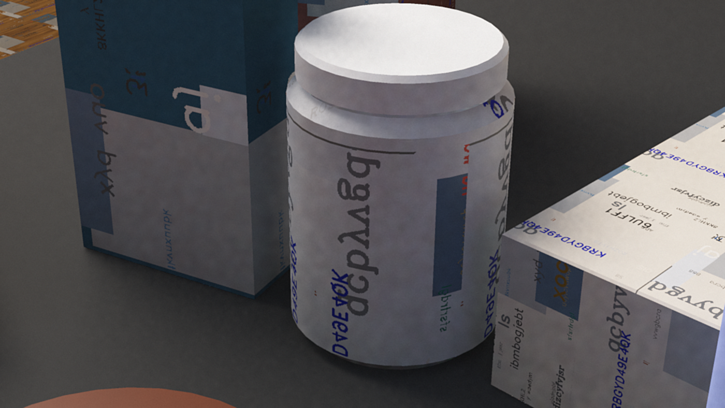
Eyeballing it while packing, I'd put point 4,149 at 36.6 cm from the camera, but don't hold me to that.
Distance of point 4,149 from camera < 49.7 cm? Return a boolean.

False

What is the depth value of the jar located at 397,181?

39.9 cm.

